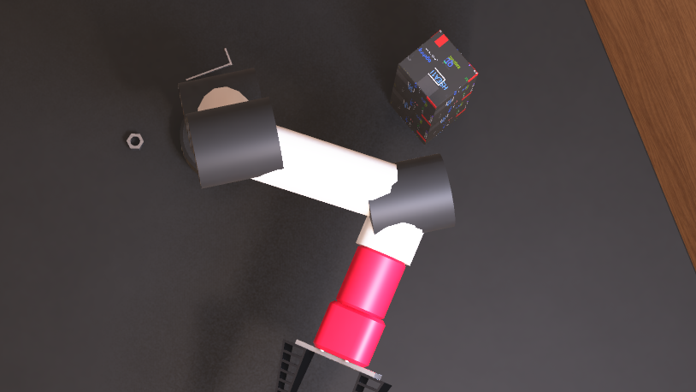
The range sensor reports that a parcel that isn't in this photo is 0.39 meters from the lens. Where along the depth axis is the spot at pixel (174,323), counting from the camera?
2.92 meters
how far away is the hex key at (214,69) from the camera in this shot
2.98 meters
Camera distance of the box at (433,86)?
2.77 meters
